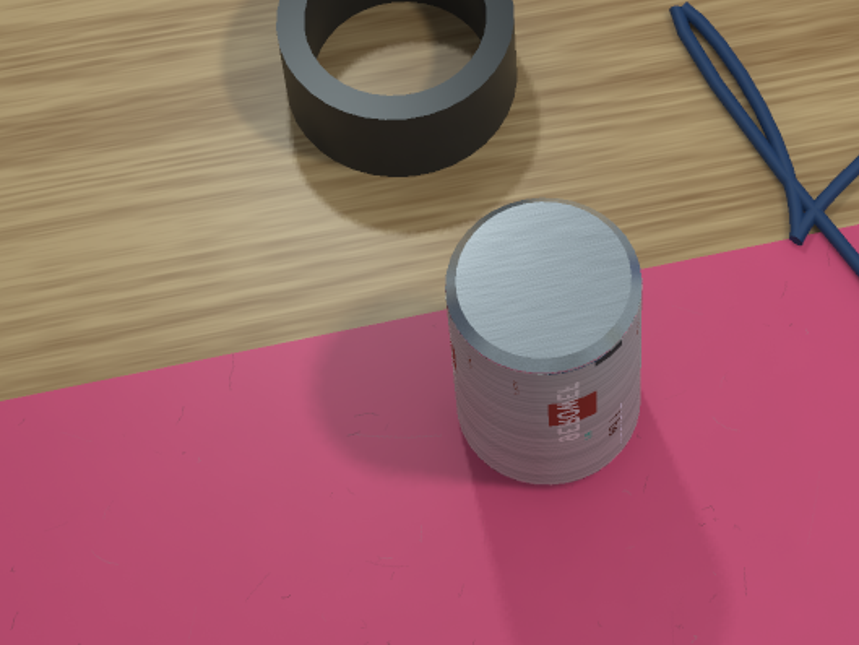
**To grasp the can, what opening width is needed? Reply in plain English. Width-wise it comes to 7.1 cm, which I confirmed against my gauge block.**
According to the information above, 7.1 cm.

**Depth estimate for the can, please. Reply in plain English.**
118.5 cm.

